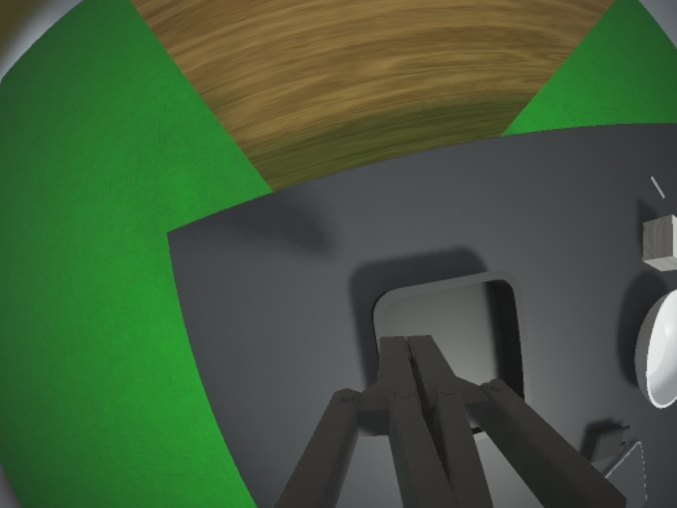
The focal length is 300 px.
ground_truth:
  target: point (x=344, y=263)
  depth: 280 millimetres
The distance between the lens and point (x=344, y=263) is 280 millimetres.
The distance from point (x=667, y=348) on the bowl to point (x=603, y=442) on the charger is 186 millimetres.
